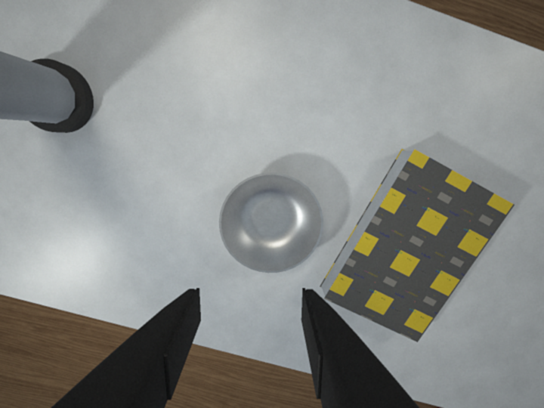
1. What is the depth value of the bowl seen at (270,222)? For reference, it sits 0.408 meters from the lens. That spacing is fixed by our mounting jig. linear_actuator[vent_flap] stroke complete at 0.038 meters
0.408 meters
